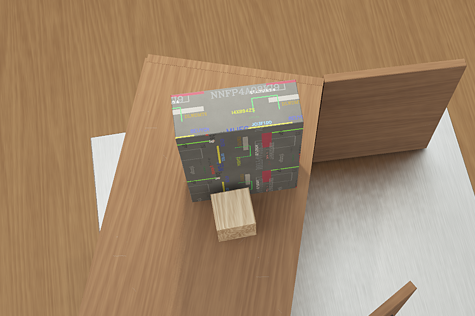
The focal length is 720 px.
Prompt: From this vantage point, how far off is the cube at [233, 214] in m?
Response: It's 0.953 m away.

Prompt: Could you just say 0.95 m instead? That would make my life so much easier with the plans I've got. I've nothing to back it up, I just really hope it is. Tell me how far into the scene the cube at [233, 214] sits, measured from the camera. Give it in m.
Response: 0.953 m from the camera.

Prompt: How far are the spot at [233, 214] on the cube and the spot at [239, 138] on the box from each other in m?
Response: That's roughly 0.145 m.

